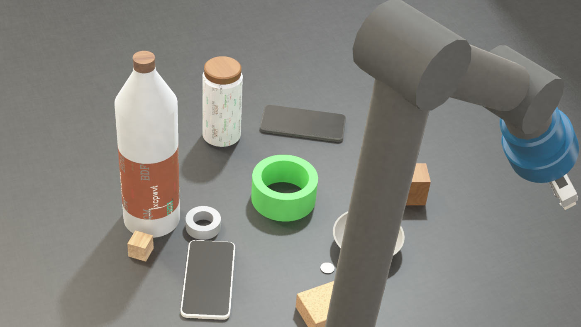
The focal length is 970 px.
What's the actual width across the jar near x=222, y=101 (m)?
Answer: Approximately 0.06 m.
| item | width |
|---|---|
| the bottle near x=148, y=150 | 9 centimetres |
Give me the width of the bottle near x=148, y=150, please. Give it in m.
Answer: From what you told me, 0.09 m.
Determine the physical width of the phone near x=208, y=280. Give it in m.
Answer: 0.07 m wide.
